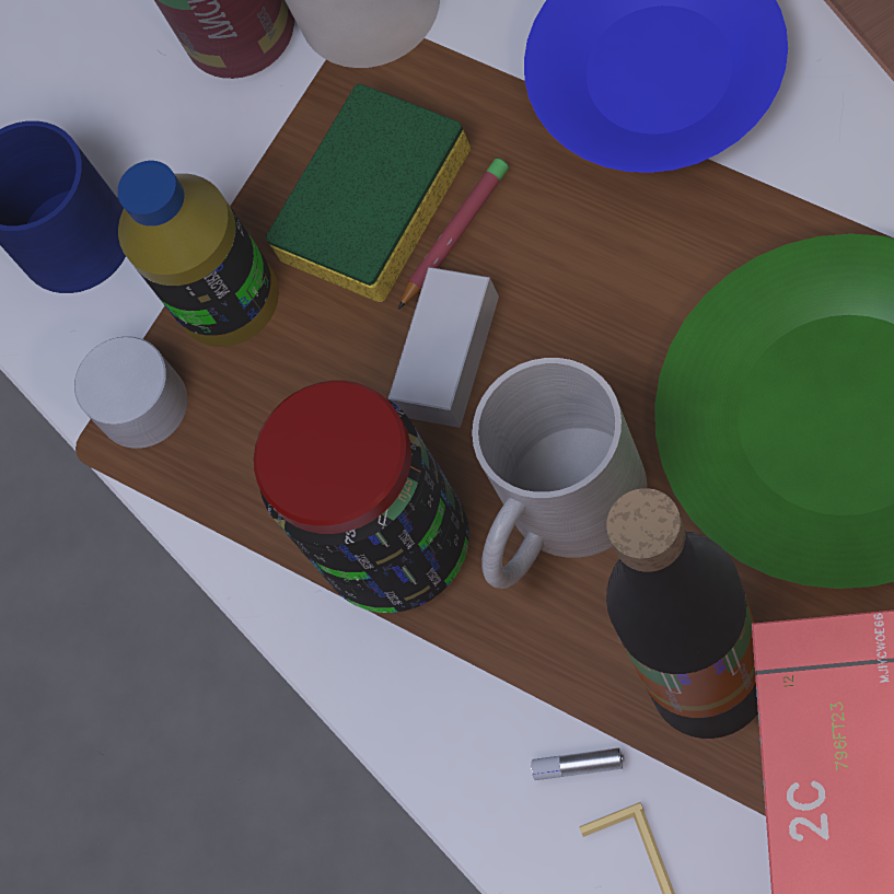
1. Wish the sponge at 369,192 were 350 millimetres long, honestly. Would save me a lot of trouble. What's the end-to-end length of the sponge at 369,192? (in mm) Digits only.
109
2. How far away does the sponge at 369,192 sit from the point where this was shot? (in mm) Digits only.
1227
